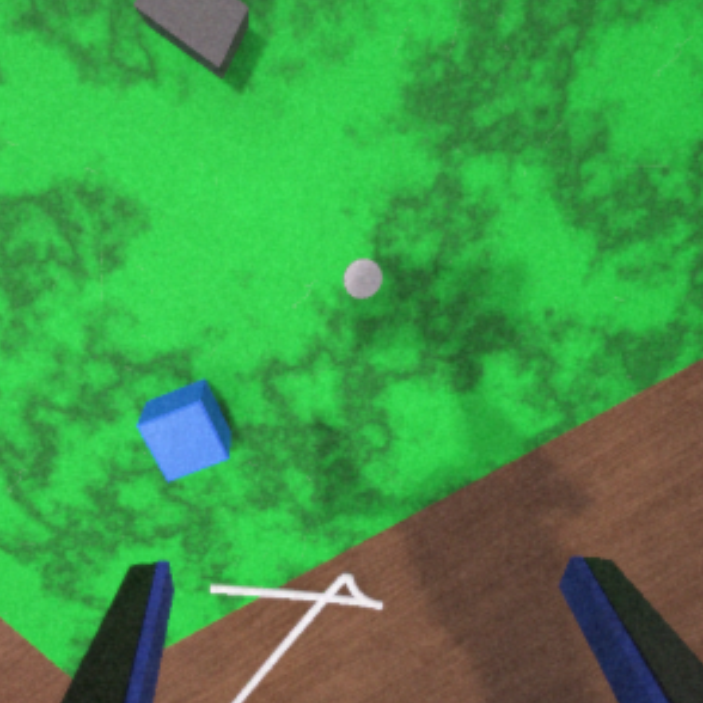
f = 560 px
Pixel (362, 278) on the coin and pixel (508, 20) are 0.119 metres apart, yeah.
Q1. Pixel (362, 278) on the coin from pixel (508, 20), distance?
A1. 0.119 metres

